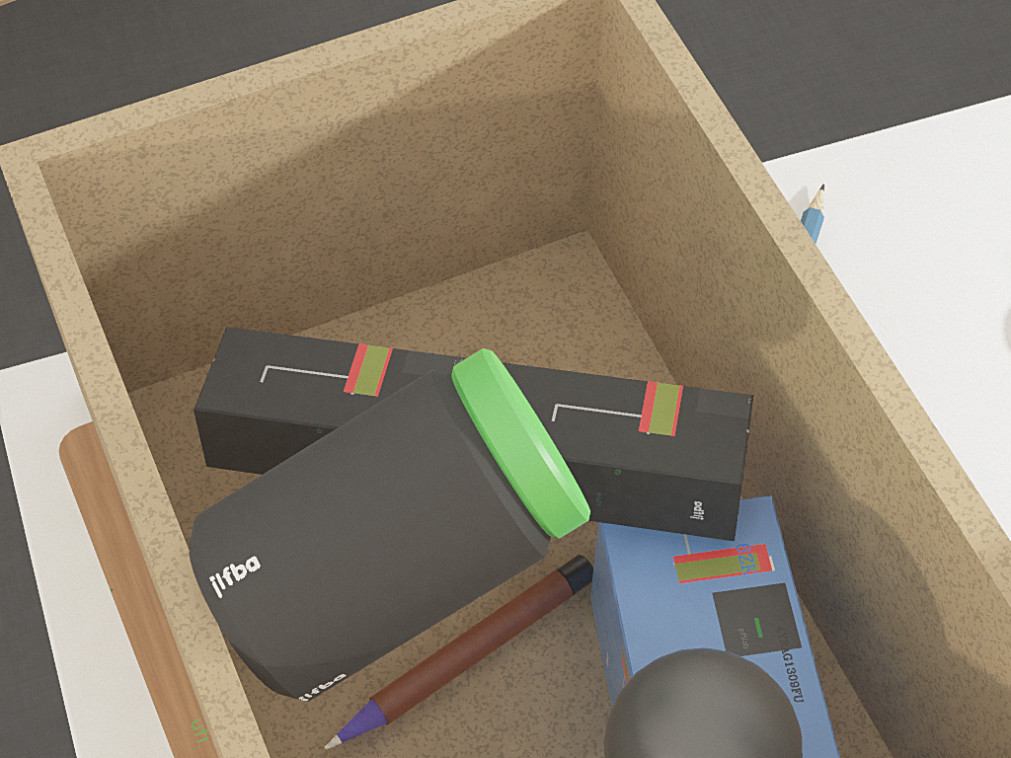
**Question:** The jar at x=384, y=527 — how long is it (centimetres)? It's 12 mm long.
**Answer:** 12 mm can't be right. It looks like about 12 centimeters.

